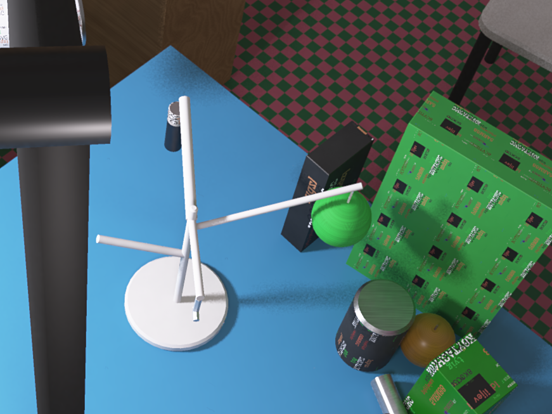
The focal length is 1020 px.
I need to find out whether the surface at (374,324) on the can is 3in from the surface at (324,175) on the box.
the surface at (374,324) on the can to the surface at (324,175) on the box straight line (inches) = 7.1
